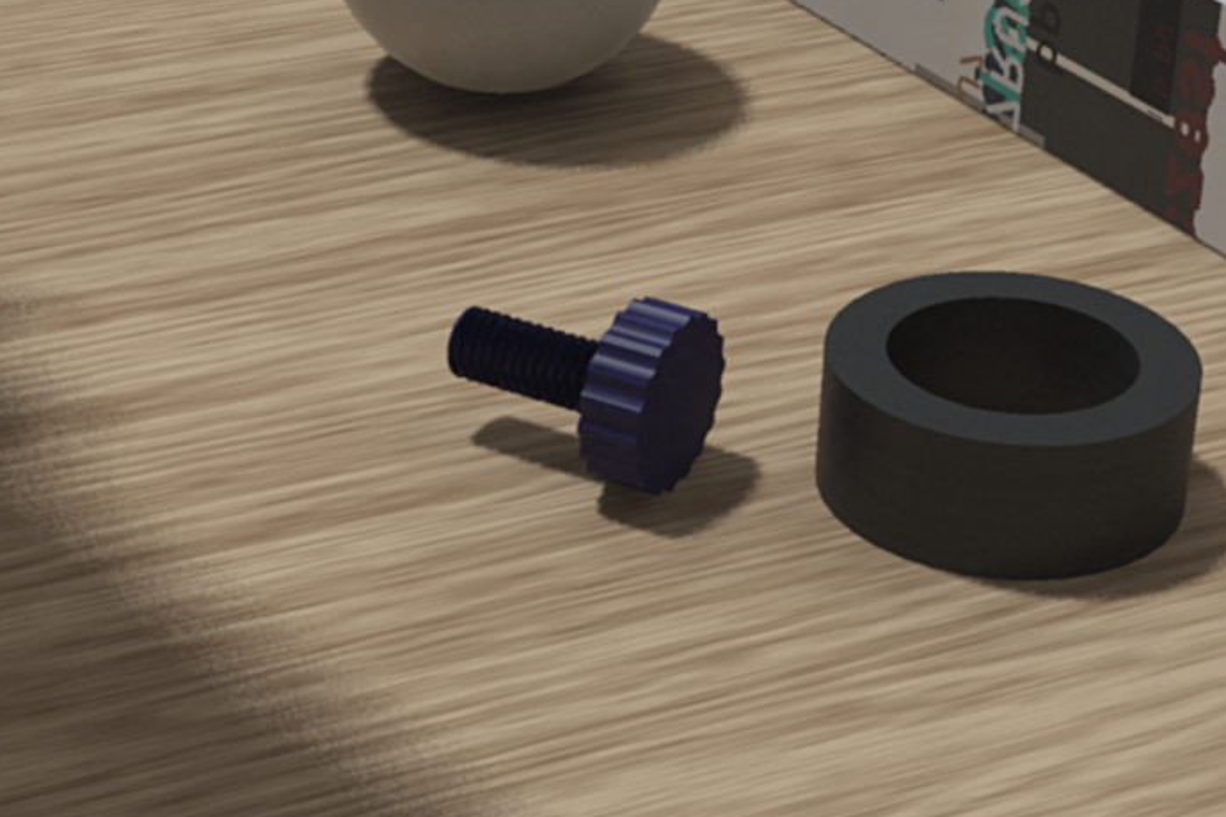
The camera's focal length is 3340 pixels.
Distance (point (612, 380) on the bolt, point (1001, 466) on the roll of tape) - 1.9 inches.
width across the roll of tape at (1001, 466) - 1.8 inches.
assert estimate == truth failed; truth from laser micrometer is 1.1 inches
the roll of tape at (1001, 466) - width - 1.1 inches.
